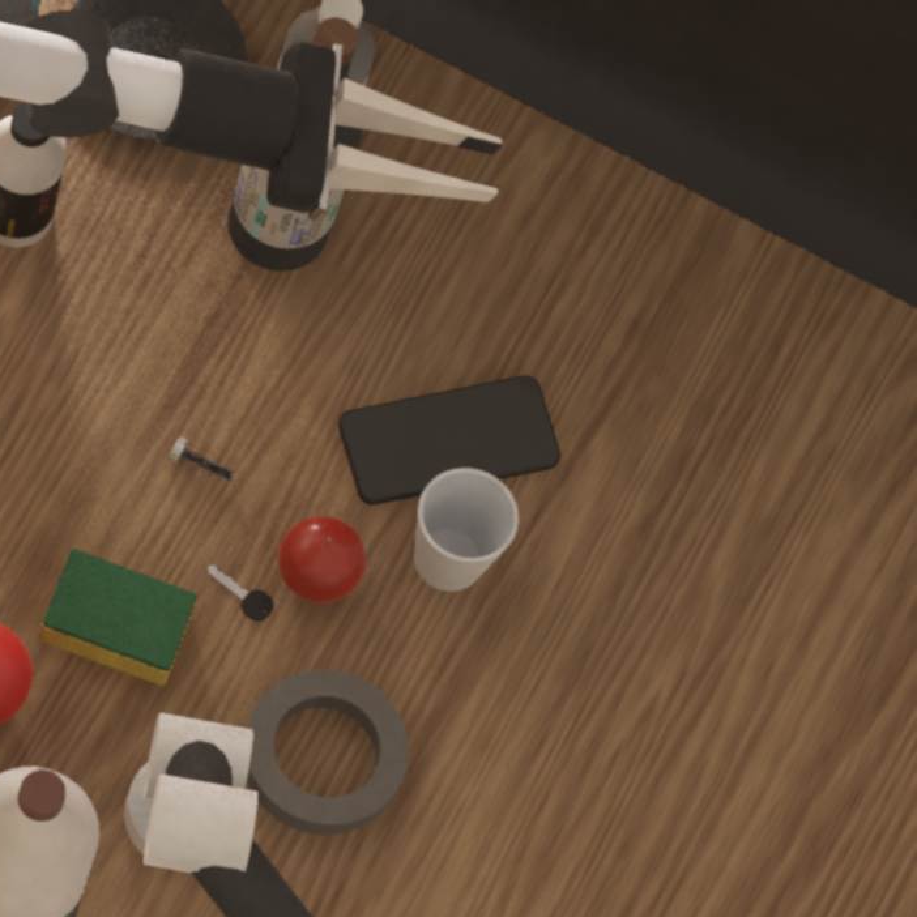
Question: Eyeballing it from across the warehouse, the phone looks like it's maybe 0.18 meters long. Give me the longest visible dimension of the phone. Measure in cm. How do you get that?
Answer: Depth ≈ 365.8 cm
Endpoints: (347, 460), (548, 420)
Span in pixels = √((548 - 347)² + (460 - 420)²) = 205 px
Focal length ≈ 5030 px
True span = depth × span in pixels / focal length = 365.8 × 205 / 5030 = 14.9 cm
